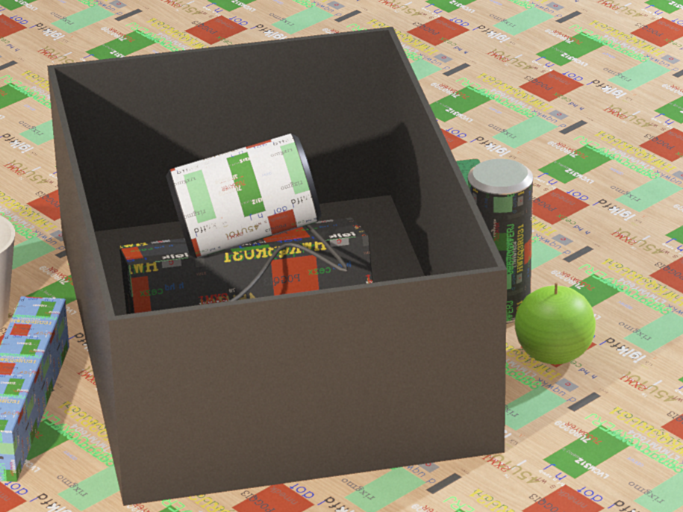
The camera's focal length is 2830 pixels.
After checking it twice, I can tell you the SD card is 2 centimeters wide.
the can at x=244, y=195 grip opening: 7 centimeters
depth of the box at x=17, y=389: 221 centimeters
